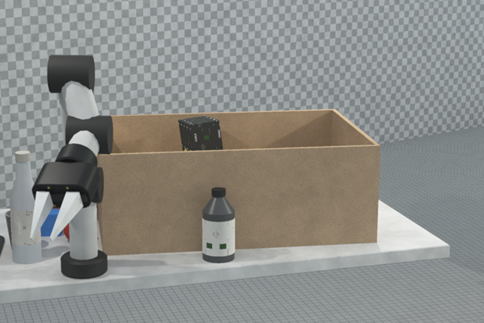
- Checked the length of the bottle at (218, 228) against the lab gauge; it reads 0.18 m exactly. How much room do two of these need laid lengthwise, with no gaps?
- 0.36 m
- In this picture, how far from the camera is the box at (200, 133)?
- 2.81 m
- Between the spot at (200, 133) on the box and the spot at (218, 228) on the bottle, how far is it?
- 0.31 m
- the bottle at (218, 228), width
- 0.08 m
